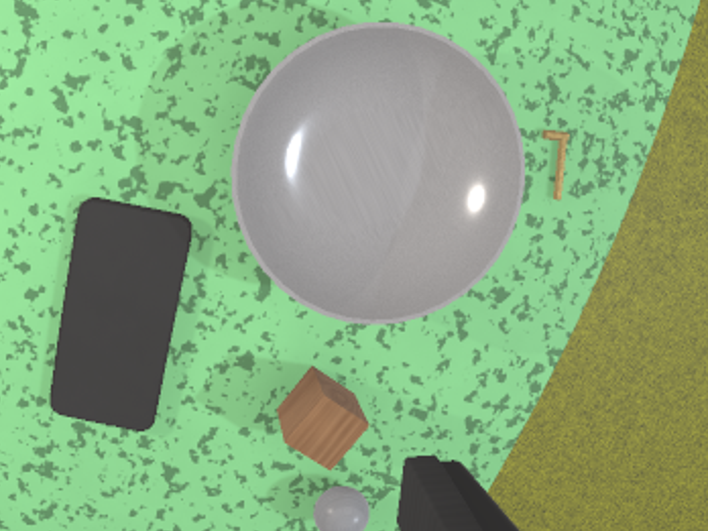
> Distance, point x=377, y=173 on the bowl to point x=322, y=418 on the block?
roughly 15.6 centimetres
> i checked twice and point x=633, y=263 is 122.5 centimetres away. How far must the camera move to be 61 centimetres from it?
61.5 centimetres
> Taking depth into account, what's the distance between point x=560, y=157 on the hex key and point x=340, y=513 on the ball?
roughly 28.3 centimetres
